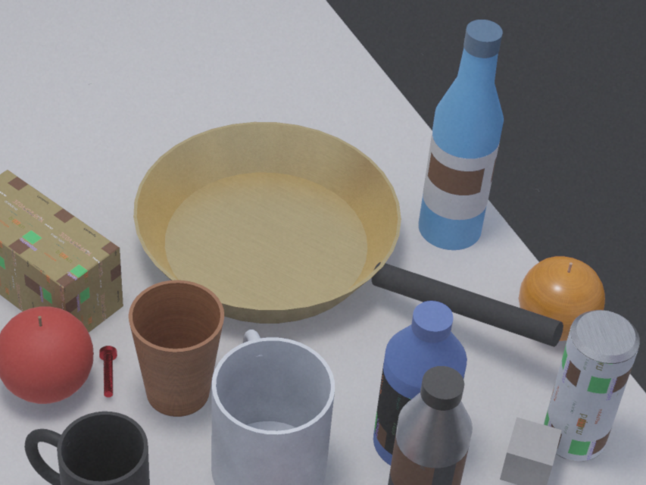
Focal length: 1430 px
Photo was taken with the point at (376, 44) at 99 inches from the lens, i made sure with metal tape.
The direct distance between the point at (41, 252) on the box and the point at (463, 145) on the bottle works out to 14.6 inches.
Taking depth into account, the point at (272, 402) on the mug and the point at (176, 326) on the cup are 4 inches apart.
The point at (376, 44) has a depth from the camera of 99 inches.
